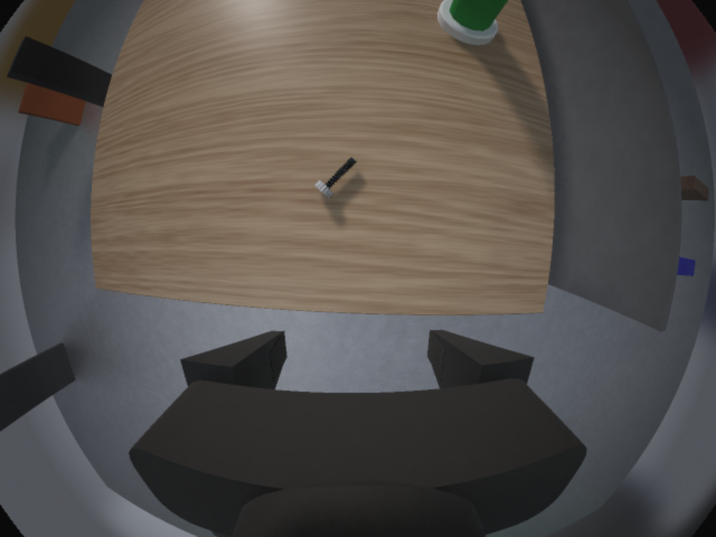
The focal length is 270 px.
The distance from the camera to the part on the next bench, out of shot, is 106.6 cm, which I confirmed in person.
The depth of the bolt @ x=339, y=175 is 28.4 cm.
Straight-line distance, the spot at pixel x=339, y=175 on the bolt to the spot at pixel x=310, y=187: 4.1 cm.
